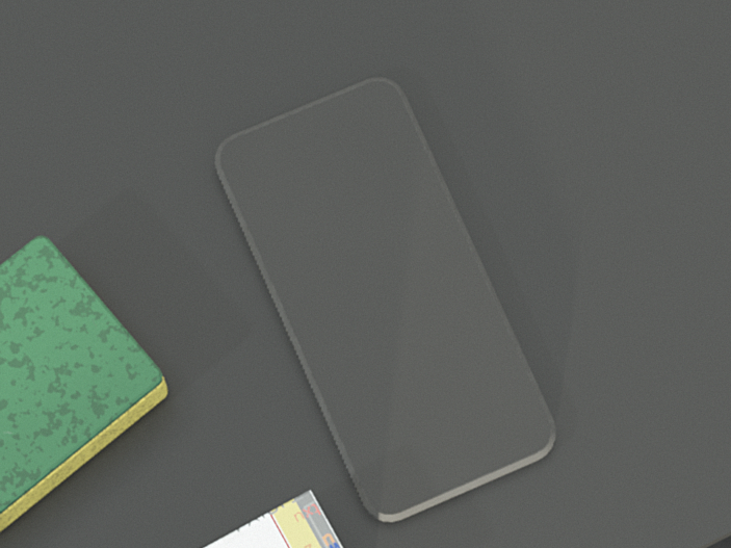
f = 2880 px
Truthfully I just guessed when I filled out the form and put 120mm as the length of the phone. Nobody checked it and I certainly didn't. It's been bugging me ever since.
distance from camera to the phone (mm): 1063
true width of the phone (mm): 76
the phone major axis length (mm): 158
